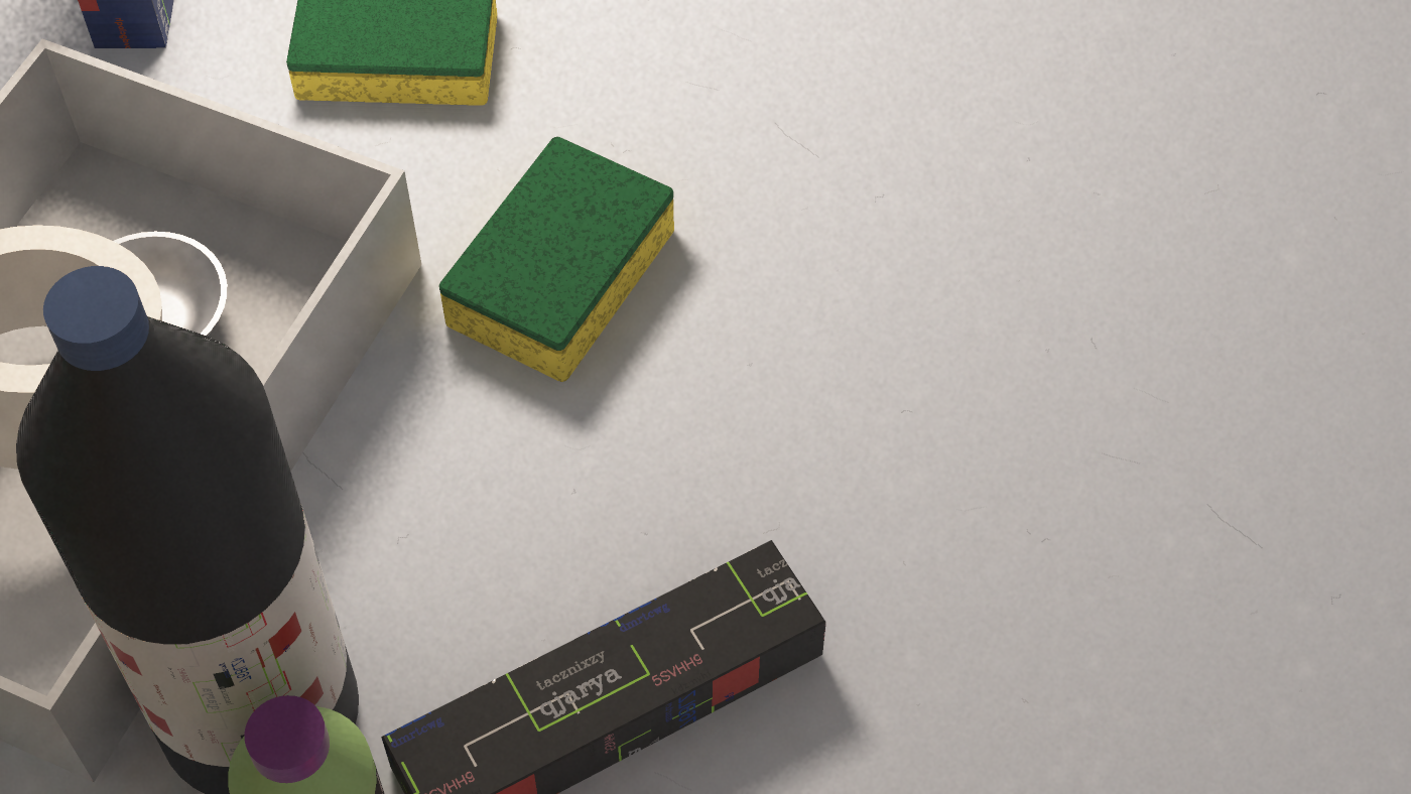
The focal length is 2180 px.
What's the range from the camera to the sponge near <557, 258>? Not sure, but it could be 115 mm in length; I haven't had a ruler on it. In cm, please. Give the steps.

Actual span ≈ 11.3 cm
Edges: (491, 348), (622, 165)
Span in pixels = √((622 − 491)² + (348 − 165)²) = 225 px
Distance = focal length × actual span / span in pixels = 2180 × 11.3 / 225 = 109.5 cm
